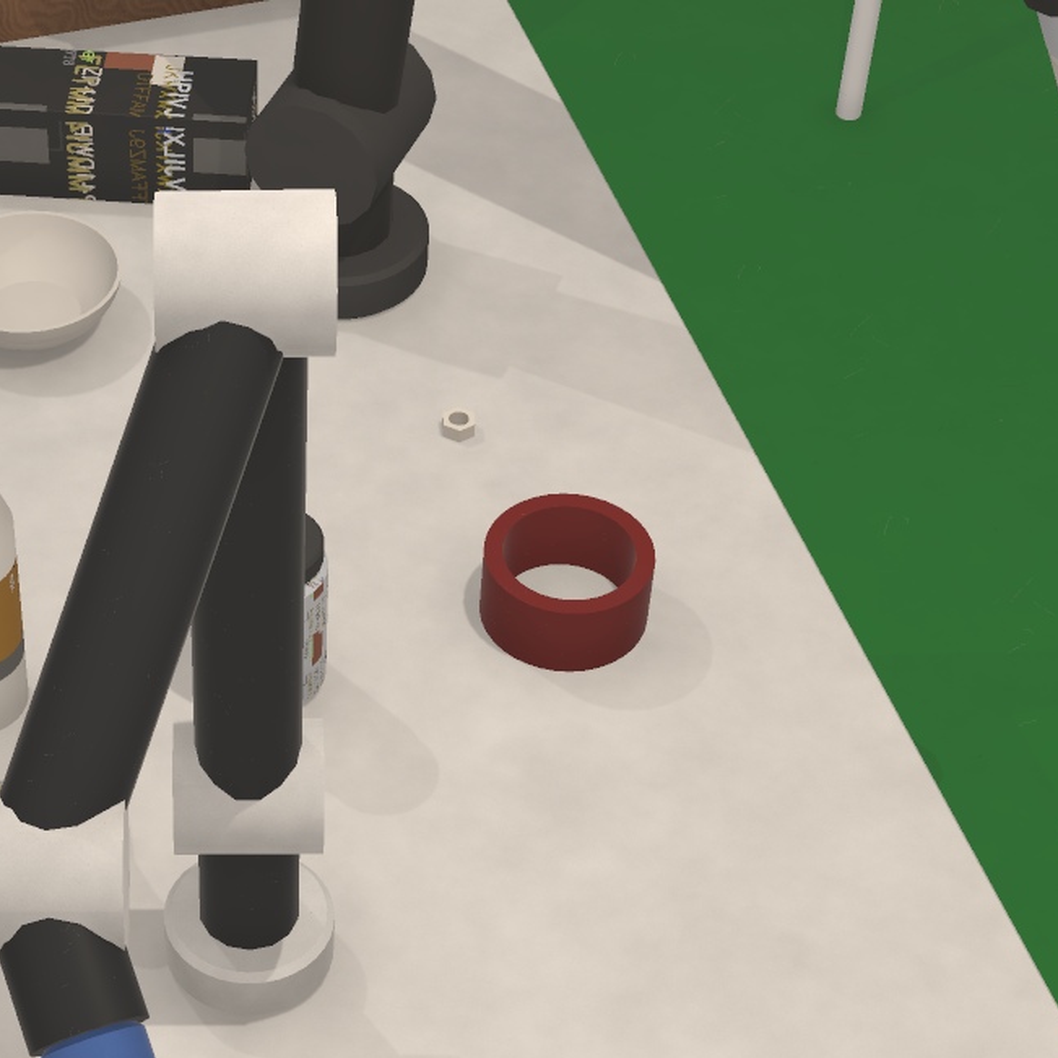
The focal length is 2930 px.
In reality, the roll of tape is 0.3 ft wide.
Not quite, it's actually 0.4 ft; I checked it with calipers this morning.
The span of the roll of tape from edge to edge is 0.4 ft.
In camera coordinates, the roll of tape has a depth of 7.3 ft.
